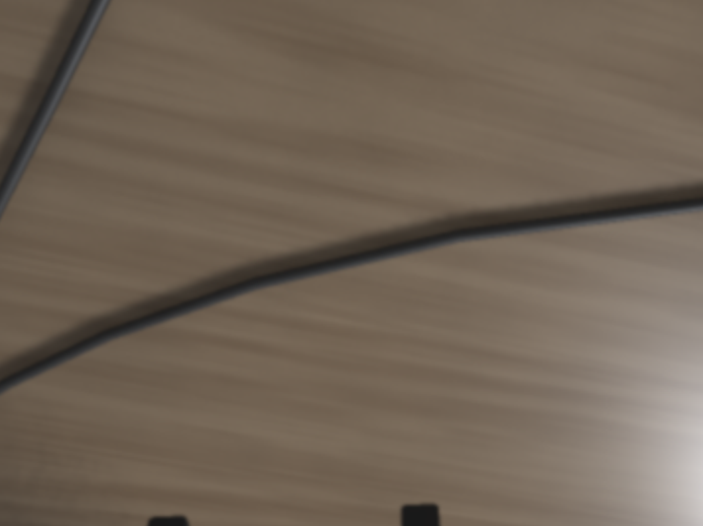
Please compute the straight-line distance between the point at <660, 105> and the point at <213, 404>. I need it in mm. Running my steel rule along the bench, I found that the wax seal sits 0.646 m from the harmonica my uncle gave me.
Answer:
roughly 147 millimetres
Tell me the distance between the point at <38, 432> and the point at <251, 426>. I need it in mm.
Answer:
My estimate is 64 millimetres.
